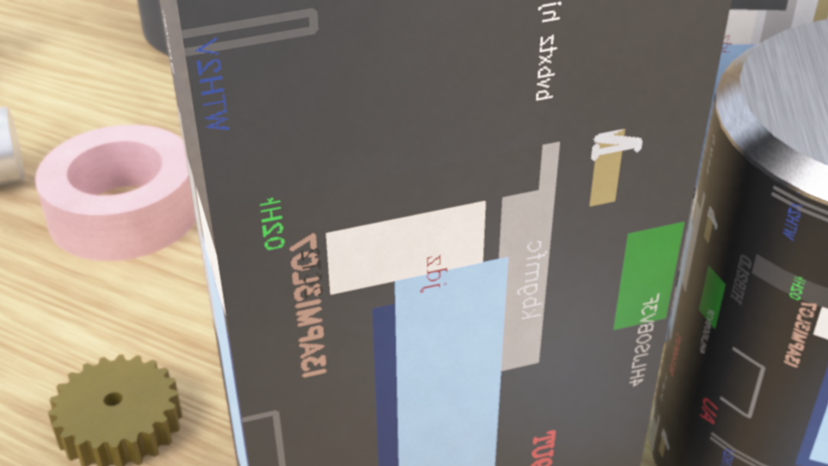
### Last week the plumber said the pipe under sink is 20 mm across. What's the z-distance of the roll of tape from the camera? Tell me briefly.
Maybe 361 mm.

